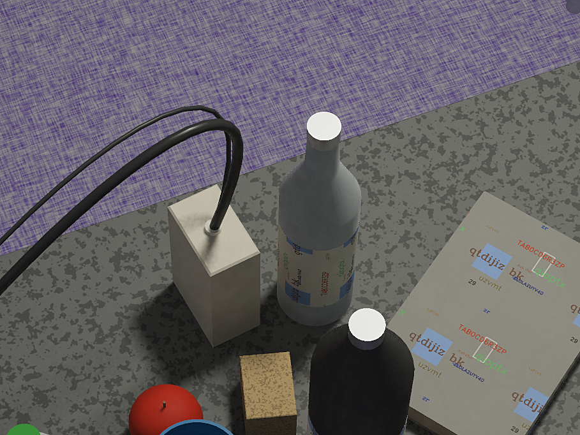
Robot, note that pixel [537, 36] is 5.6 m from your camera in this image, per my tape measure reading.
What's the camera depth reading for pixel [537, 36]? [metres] 5.6 m
